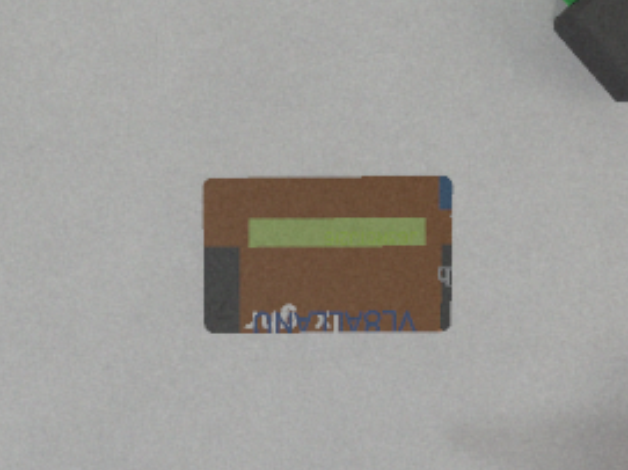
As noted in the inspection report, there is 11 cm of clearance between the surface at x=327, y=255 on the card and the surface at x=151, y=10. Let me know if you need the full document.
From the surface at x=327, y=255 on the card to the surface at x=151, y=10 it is 11 cm.
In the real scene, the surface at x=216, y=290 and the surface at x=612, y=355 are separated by 14.9 cm, point to point.
